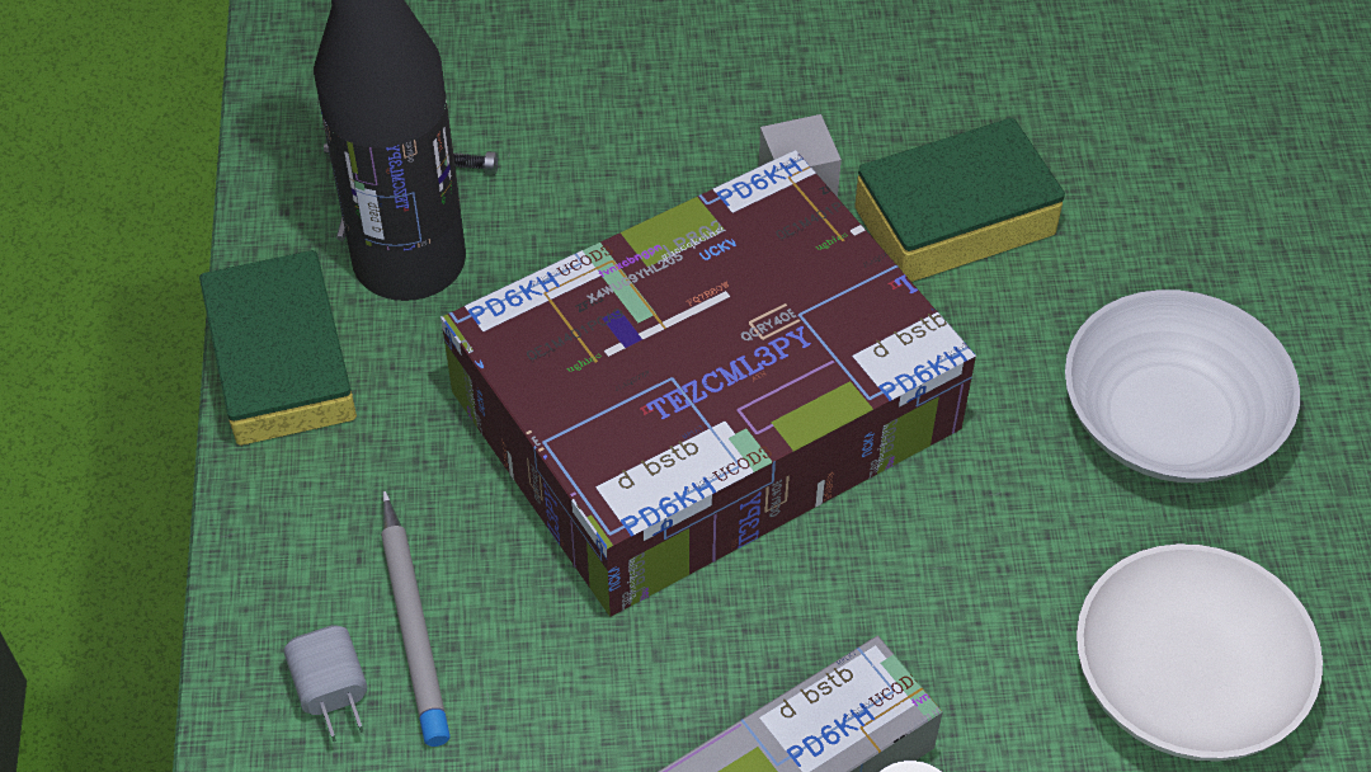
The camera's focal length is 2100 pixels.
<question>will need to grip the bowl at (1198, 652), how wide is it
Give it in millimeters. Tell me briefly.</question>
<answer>Looks like 109 mm.</answer>
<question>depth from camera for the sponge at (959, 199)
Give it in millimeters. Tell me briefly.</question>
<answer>Around 1091 mm.</answer>
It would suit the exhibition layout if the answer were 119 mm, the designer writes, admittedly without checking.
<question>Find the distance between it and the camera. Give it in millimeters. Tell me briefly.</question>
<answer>1091 mm.</answer>
